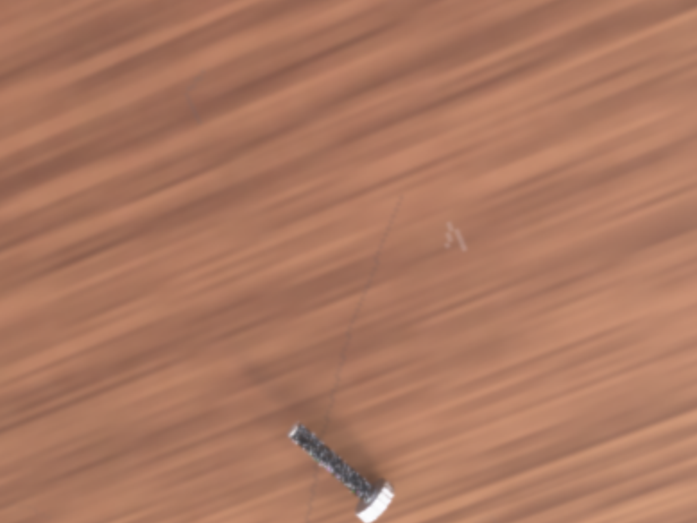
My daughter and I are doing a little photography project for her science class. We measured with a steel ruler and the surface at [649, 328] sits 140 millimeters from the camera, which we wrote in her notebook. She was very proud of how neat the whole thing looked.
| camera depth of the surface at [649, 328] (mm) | 140 |
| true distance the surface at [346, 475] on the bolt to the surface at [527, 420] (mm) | 31 |
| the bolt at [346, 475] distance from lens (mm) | 146 |
